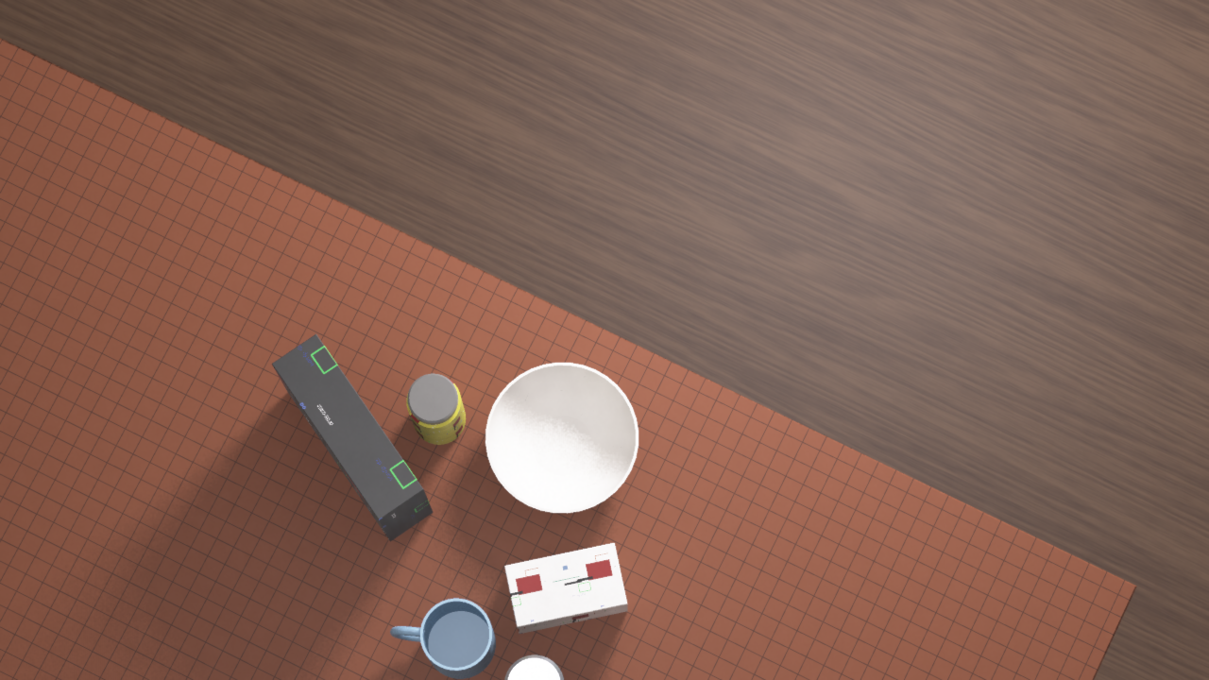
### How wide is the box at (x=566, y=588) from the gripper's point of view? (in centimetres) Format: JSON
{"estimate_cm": 8}

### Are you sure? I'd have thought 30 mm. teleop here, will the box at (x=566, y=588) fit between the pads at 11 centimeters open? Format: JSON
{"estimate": true}

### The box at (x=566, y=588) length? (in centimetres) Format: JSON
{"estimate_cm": 12}

